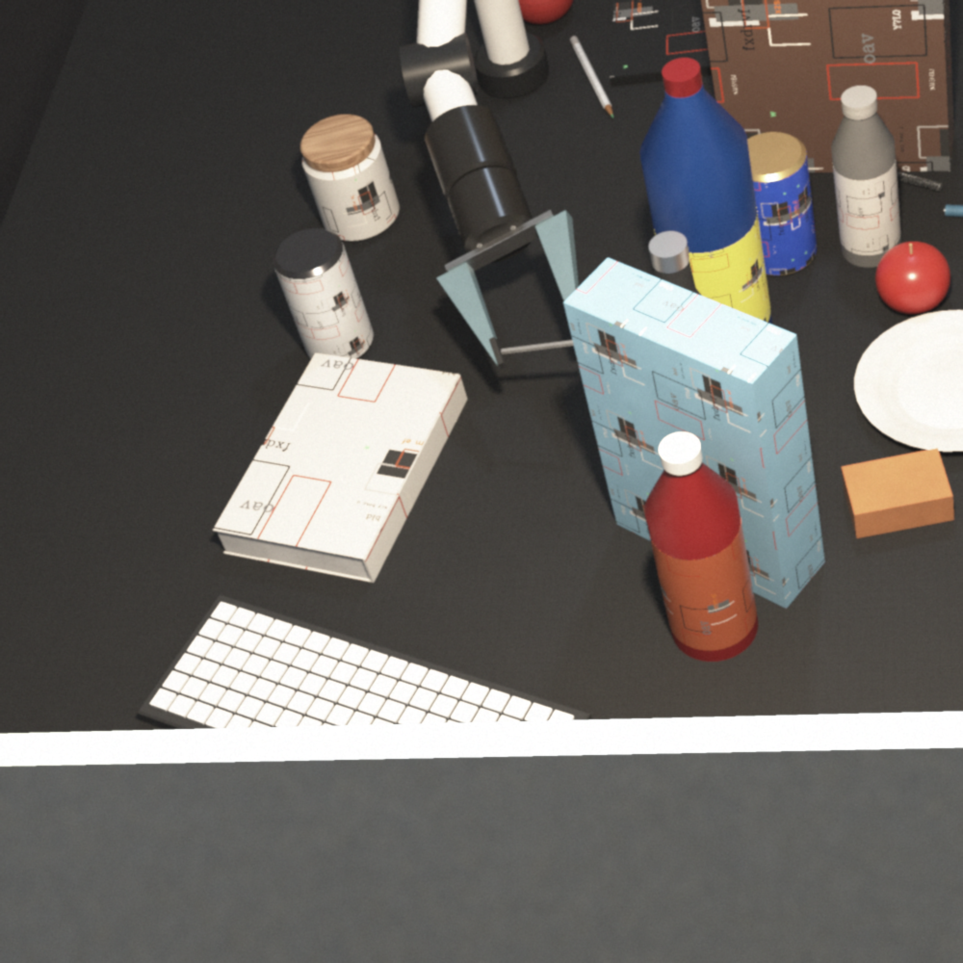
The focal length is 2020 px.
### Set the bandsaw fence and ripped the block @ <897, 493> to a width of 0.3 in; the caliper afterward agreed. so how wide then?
It looks closer to 0.3 feet, so I'd double-check that 0.3 in.

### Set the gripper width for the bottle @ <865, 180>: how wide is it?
Around 0.2 feet across.

